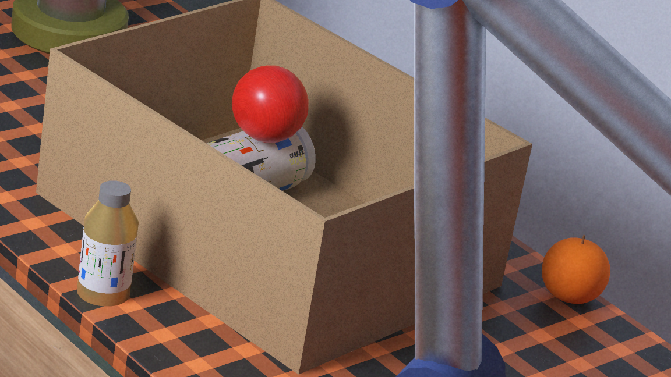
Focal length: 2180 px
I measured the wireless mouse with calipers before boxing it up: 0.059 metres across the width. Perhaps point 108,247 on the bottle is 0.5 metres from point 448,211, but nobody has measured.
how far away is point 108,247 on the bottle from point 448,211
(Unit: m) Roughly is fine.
0.4 metres
